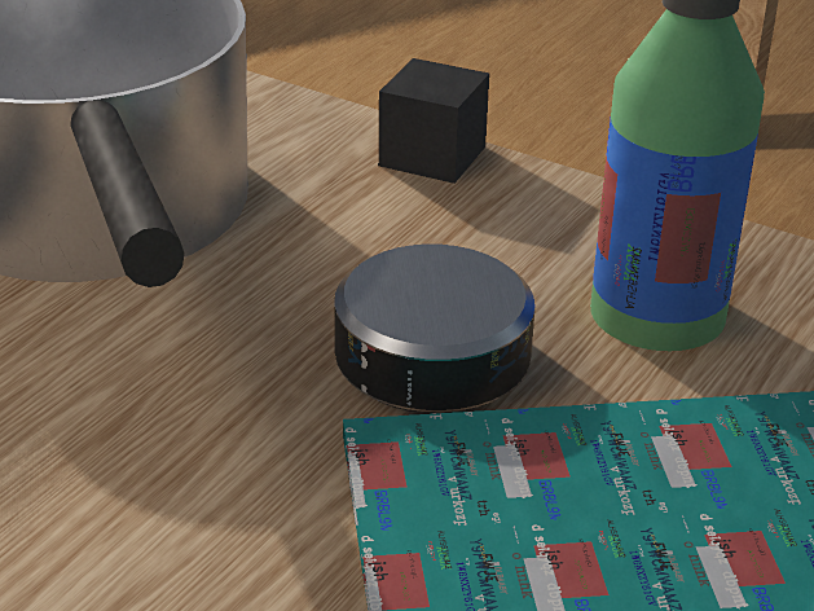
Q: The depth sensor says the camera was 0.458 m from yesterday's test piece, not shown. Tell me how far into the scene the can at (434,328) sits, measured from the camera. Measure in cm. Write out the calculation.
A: True size ≈ 8.2 cm
Edge pixels: (334, 328), (532, 328)
Size in the image = 532 - 334 = 198 px
Focal length ≈ 1520 px
Distance = focal length · true size / size in the image = 1520 · 8.2 / 198 = 62.9 cm
